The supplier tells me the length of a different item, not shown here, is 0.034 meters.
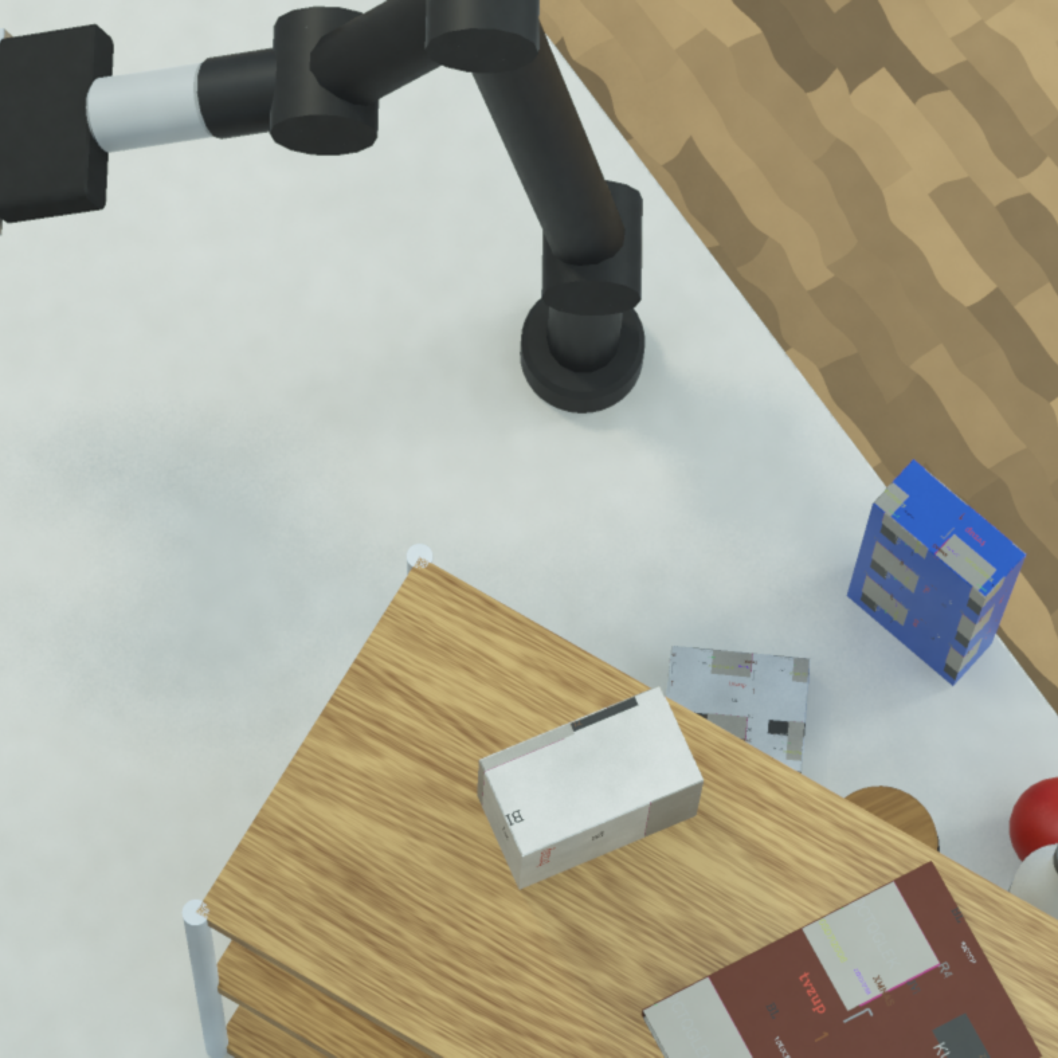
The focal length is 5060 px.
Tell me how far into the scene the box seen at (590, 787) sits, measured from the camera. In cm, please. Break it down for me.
Physical span ~ 11.6 cm
Endpoints: (492, 827), (686, 746)
Span in the image = sqrt((686 - 492)**2 + (827 - 746)**2) = 210 px
Distance = focal length * physical span / span in the image = 5060 * 11.6 / 210 = 279.5 cm
